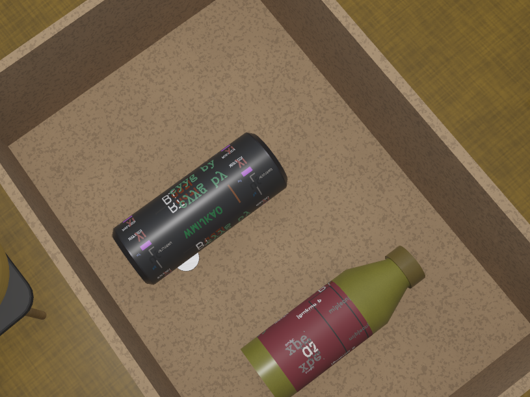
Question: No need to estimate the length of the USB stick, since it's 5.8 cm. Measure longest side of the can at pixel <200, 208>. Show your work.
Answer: Distance from the camera ≈ 60.8 cm
Edge pixels: (128, 260), (272, 154)
Span in pixels = √((272 − 128)² + (260 − 154)²) = 179 px
Focal length ≈ 830 px
Physical span = distance from the camera × span in pixels ÷ focal length = 60.8 × 179 ÷ 830 = 13.1 cm
